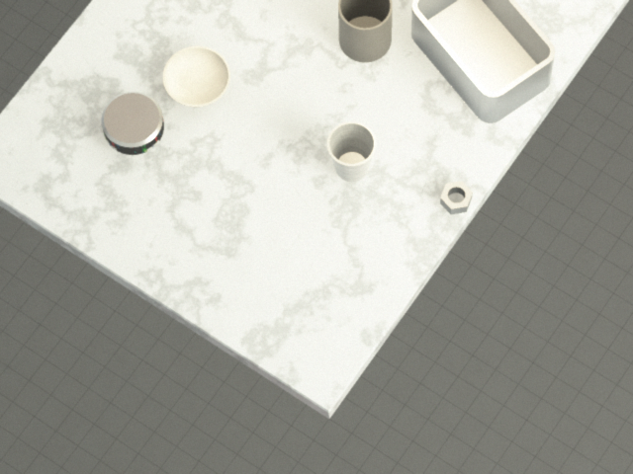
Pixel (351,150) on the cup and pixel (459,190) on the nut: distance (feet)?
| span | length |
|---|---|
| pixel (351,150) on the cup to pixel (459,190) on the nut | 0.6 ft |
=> 0.6
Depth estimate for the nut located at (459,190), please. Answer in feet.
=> 12.1
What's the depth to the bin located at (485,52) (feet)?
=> 12.4
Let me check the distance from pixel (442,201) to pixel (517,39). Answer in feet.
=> 1
